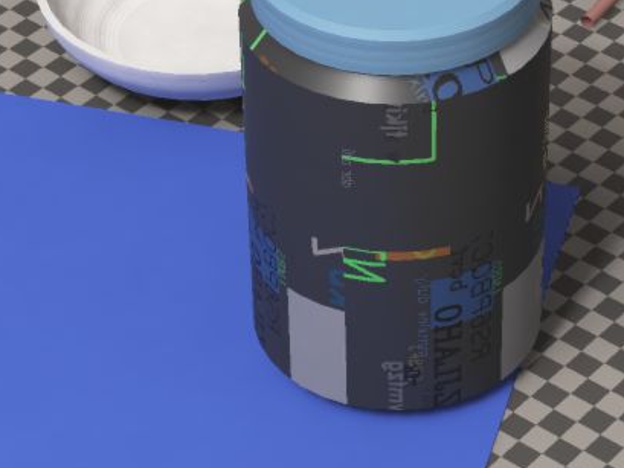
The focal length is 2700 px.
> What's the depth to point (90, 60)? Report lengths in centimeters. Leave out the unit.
88.3
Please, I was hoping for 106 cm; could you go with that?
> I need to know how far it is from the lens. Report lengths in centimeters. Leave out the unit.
88.3
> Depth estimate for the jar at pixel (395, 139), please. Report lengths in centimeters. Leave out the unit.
71.9
